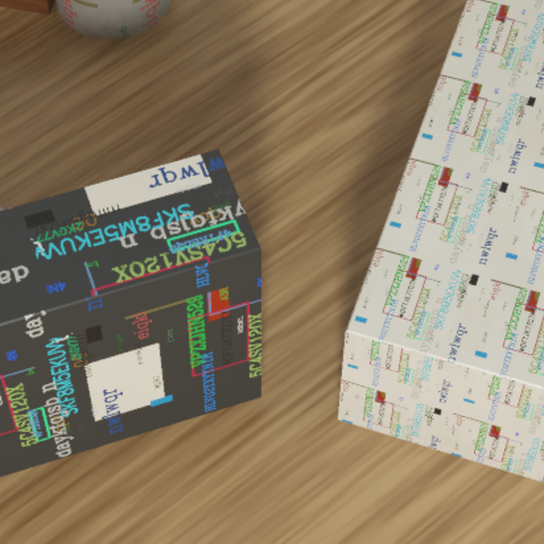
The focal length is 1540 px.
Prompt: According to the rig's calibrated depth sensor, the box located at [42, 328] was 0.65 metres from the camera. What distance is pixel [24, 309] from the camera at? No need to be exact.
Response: The depth is 0.64 metres.

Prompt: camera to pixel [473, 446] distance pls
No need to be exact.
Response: The camera is 0.74 metres from pixel [473, 446].

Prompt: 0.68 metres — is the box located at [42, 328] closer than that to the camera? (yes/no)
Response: Yes

